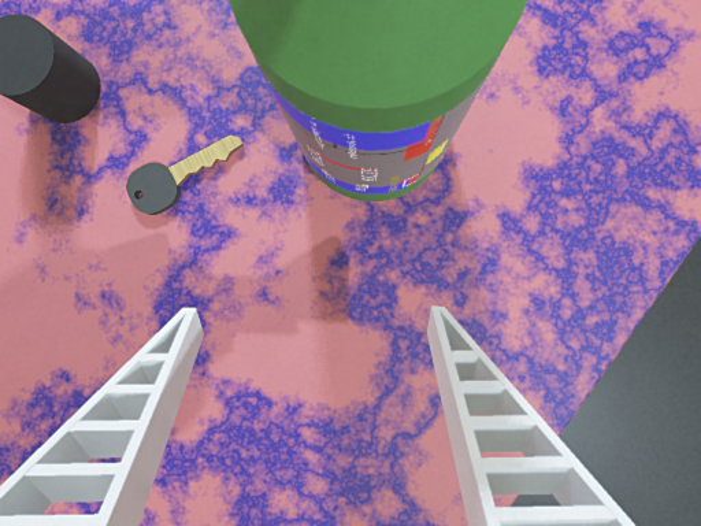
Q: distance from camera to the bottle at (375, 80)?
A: Around 3 inches.
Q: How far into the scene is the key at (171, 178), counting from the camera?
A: 6.9 inches, roughly.
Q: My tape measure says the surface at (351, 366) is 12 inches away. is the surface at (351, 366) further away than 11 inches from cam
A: yes
